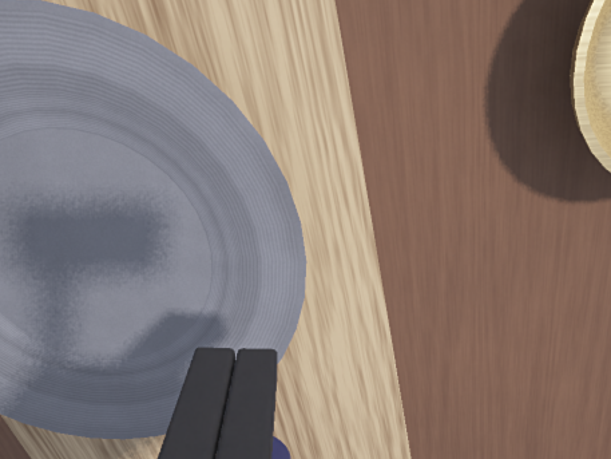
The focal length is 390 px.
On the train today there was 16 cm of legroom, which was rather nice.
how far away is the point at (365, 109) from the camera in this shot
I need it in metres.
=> 0.152 m.
